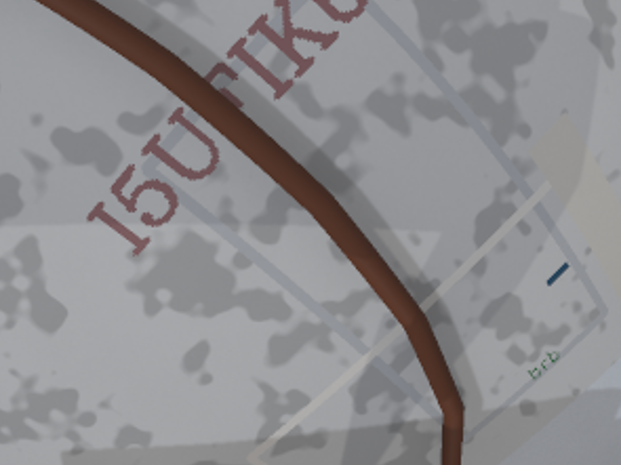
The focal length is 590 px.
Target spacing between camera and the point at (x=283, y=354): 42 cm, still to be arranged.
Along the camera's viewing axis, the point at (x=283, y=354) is 9.8 cm out.
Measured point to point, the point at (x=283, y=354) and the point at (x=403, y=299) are 2.3 cm apart.
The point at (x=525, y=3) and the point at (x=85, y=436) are 10.7 cm apart.
